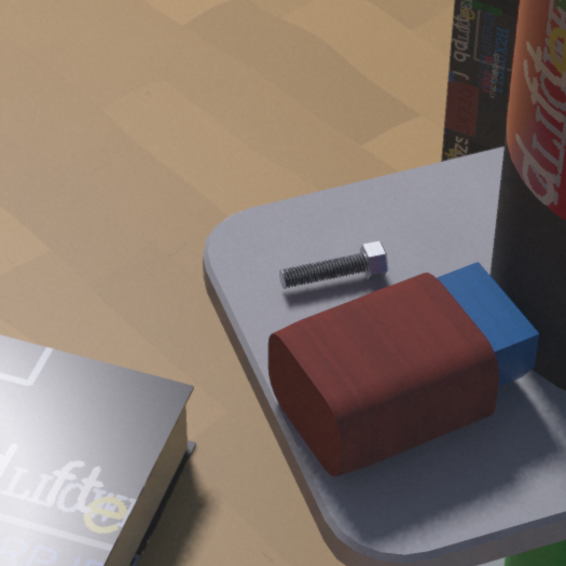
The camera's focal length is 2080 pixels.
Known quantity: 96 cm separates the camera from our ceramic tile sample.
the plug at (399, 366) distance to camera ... 36 cm
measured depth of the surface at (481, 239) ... 41 cm
